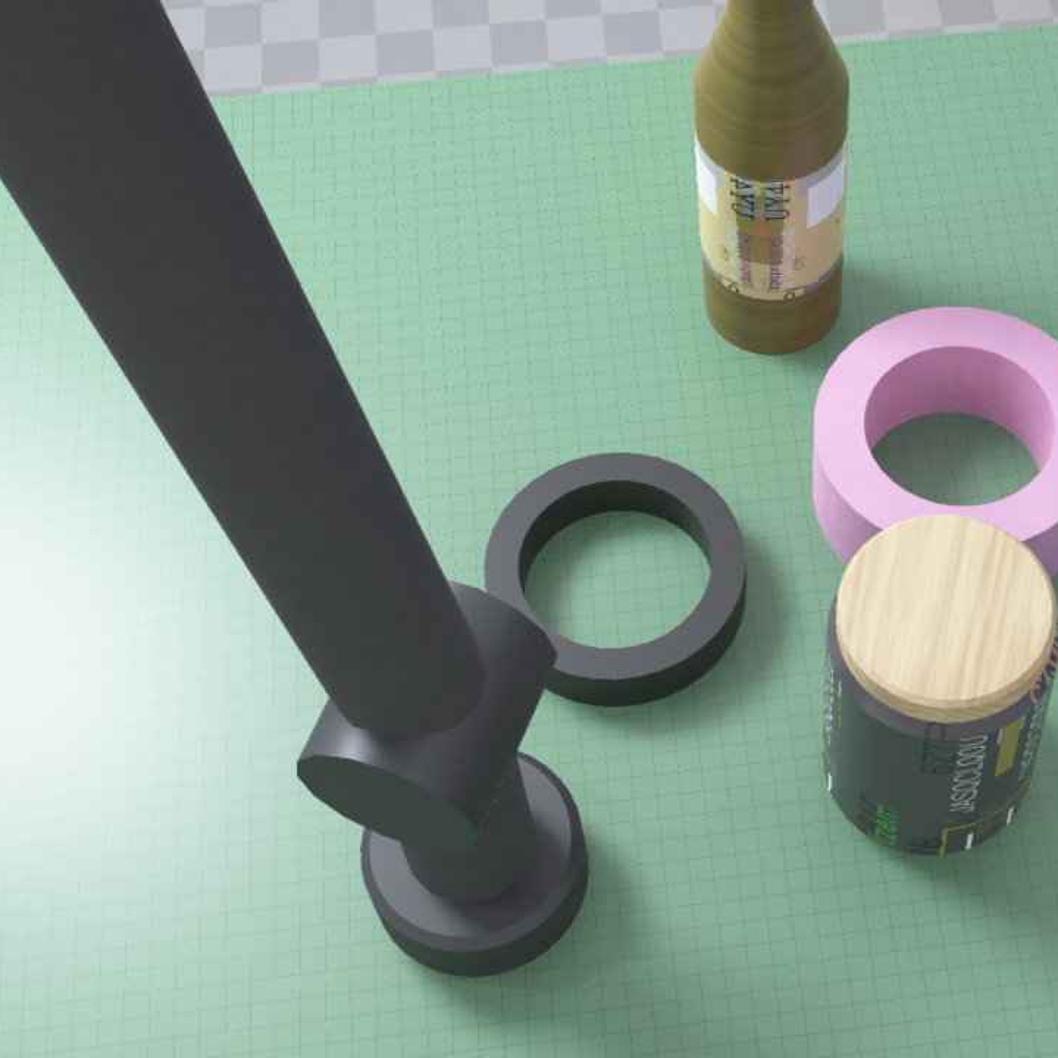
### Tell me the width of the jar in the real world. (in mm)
77 mm

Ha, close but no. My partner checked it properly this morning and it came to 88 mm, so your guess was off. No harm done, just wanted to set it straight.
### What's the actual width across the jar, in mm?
88 mm

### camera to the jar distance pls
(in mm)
823 mm

